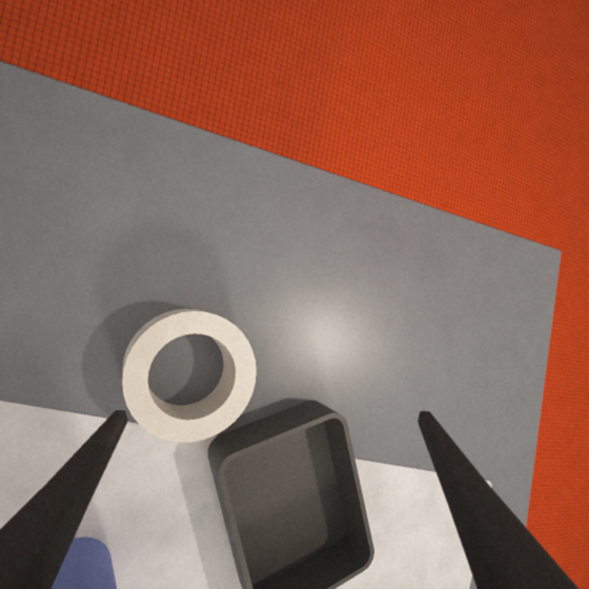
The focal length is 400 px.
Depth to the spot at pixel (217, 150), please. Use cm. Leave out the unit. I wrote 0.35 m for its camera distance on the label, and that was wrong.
40.5
